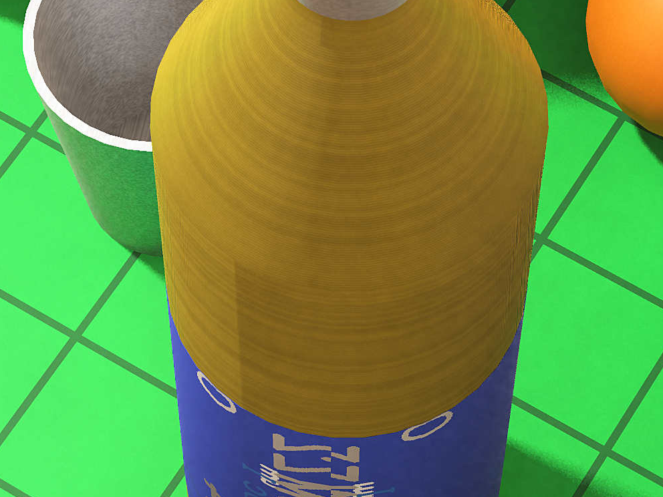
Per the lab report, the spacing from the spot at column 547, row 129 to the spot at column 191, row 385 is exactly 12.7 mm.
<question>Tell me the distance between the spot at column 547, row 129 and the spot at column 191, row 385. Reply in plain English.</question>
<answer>Roughly 12.7 cm. The 12.7 mm figure must have the wrong number or unit.</answer>
